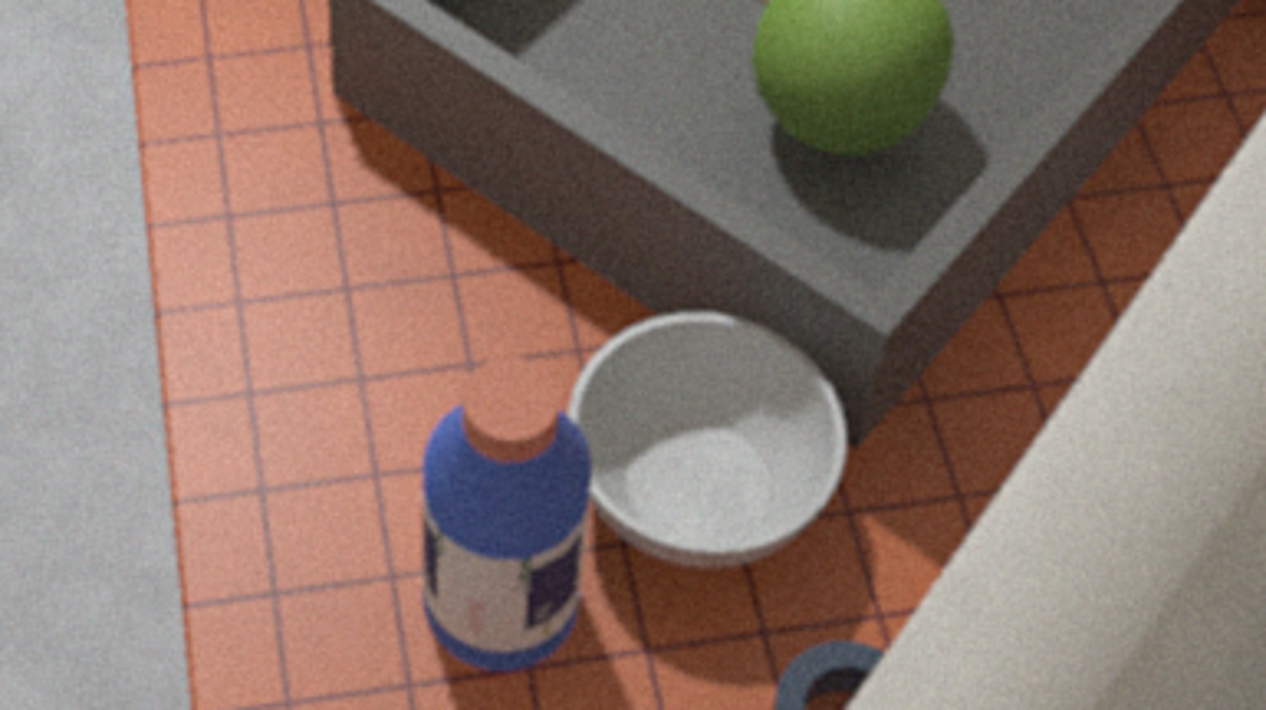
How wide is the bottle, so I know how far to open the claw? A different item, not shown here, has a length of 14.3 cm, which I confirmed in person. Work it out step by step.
Distance ~ 75.6 cm
Endpoints: (425, 514), (586, 514)
Span in pixels = 586 - 425 = 161 px
Focal length ~ 2390 px
Physical span = distance * span in pixels / focal length = 75.6 * 161 / 2390 = 5.1 cm
